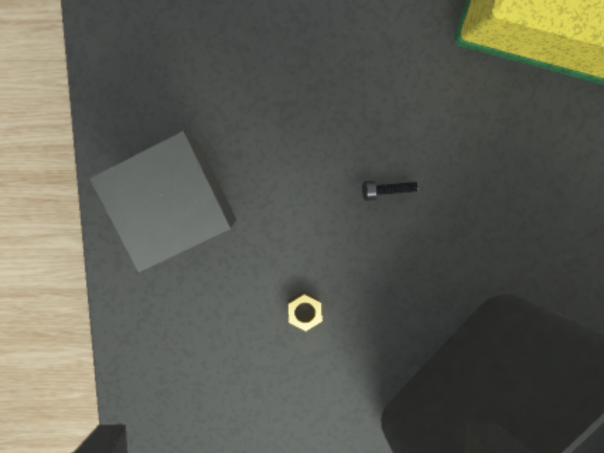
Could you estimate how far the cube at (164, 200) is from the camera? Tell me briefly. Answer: It's about 0.165 m away.
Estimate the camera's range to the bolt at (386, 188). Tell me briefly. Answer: I'd say 0.21 m.
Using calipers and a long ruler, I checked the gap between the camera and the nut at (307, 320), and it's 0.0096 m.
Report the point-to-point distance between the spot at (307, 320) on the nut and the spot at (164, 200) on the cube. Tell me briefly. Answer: roughly 0.096 m
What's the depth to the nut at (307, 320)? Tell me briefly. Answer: About 0.214 m, going by the photo. Is 0.0096 m a typo?
